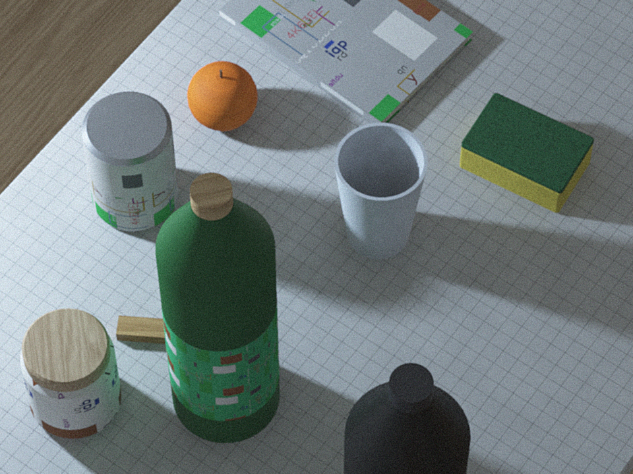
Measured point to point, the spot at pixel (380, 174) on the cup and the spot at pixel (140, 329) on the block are 0.24 m apart.
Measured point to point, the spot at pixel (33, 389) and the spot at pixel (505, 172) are 0.45 m apart.
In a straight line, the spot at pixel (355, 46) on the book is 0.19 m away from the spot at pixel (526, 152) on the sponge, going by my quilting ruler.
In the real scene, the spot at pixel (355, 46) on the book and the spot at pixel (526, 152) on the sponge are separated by 0.19 m, point to point.
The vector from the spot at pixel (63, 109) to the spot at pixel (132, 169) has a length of 1.14 m.
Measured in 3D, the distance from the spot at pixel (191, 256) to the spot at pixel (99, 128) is 0.27 m.
